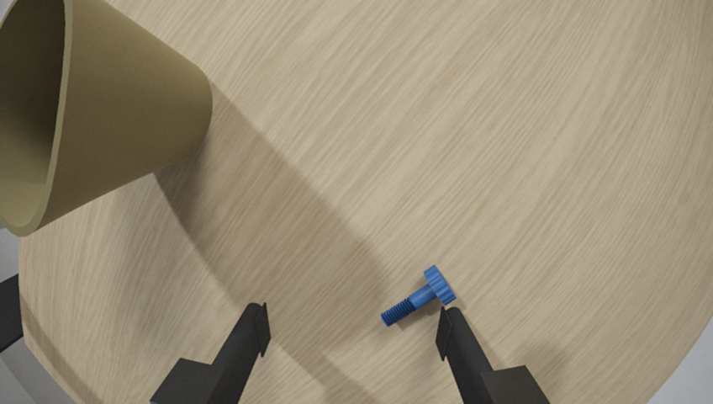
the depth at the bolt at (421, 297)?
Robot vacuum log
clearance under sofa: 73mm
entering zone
The z-distance from the camera to the bolt at (421, 297) is 126mm.
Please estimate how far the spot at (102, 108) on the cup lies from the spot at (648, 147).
Taking depth into account, the spot at (102, 108) on the cup and the spot at (648, 147) are 255mm apart.
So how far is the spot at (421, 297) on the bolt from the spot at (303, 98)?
The spot at (421, 297) on the bolt and the spot at (303, 98) are 102mm apart.
